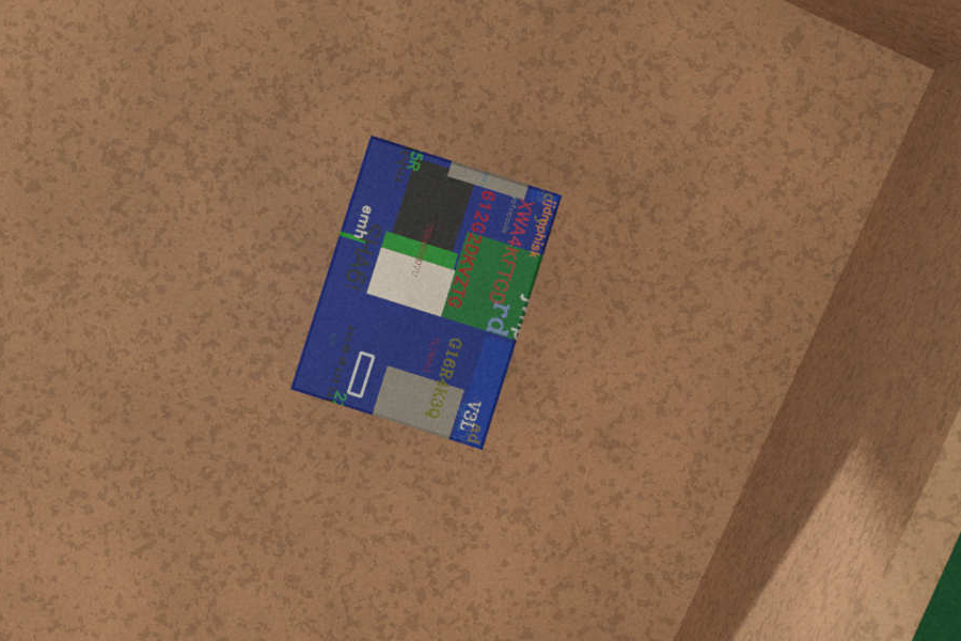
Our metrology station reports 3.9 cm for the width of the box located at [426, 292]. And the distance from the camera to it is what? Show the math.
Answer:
Actual span ≈ 3.9 cm, as given
Edge pixels: (331, 262), (522, 322)
Span in the image = √((522 − 331)² + (322 − 262)²) = 200 px
Focal length ≈ 1970 px
Depth = focal length × actual span ÷ span in the image = 1970 × 3.9 ÷ 200 = 38.4 cm
